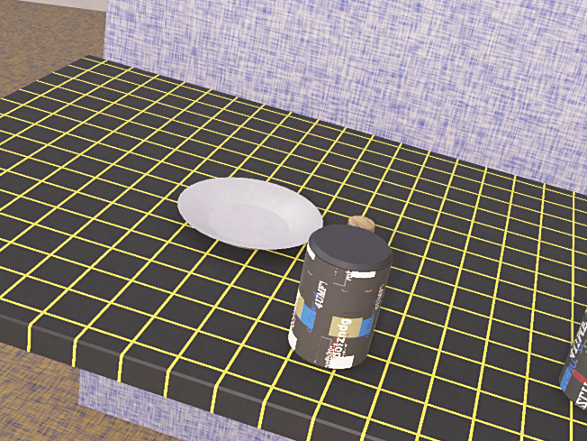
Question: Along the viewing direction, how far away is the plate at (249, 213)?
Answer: 38.7 in

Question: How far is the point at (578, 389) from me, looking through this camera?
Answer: 30.2 in

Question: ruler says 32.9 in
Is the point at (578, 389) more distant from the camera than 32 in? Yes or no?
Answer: yes

